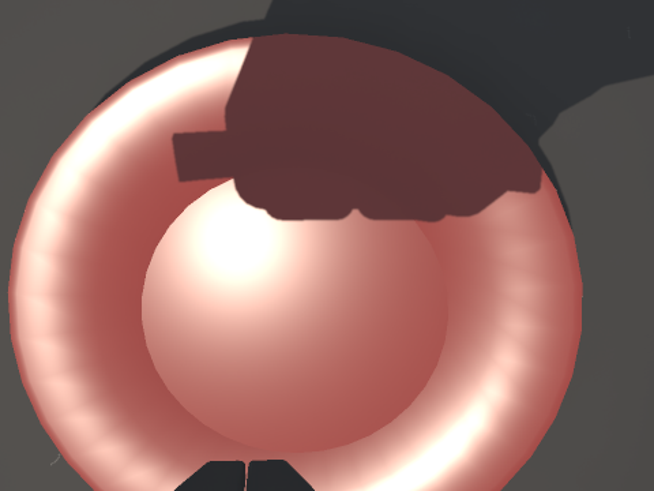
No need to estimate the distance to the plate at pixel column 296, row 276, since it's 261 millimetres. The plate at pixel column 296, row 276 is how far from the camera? 261 millimetres
